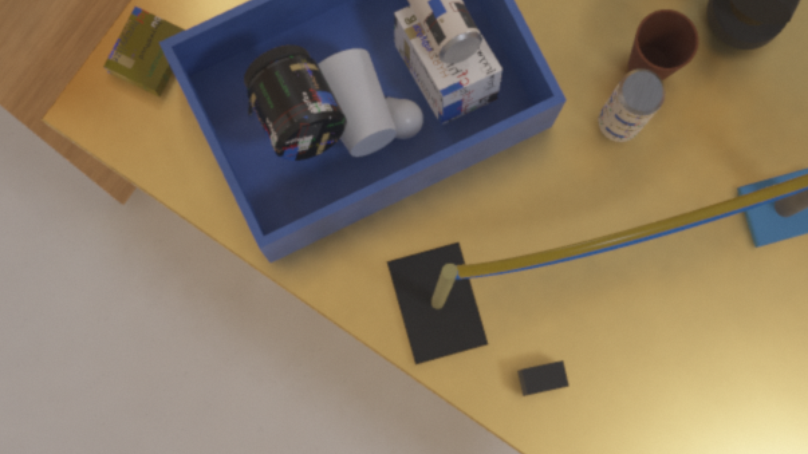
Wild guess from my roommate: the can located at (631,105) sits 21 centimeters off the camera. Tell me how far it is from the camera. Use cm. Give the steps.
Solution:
Physical size ~ 5.0 cm
Endpoints: (612, 93), (650, 118)
Size in the image = sqrt((650 - 612)**2 + (118 - 93)**2) = 45 px
Focal length ~ 1190 px
Depth = focal length * physical size / size in the image = 1190 * 5.0 / 45 = 132.2 cm
